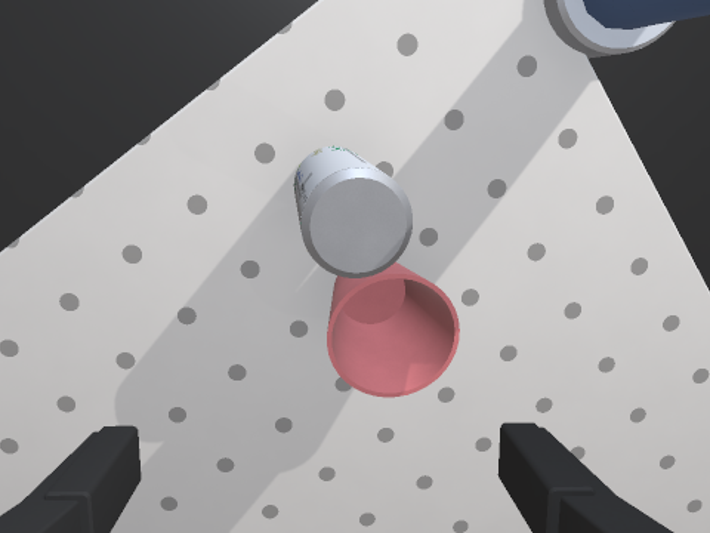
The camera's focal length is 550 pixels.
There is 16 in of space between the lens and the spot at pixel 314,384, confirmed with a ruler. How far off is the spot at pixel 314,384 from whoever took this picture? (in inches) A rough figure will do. 16 in.
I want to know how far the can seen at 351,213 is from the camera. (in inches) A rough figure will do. 9 in.
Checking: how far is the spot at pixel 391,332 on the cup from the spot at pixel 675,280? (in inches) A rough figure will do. 9 in.
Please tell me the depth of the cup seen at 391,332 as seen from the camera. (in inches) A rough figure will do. 15 in.
